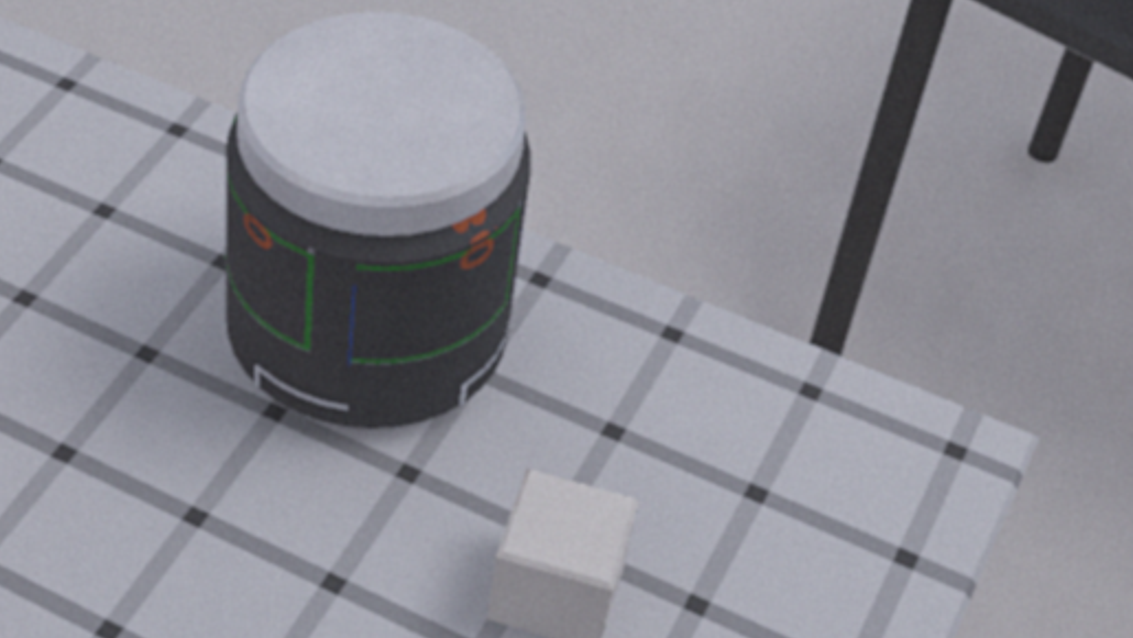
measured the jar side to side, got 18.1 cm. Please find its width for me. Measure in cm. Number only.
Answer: 18.1
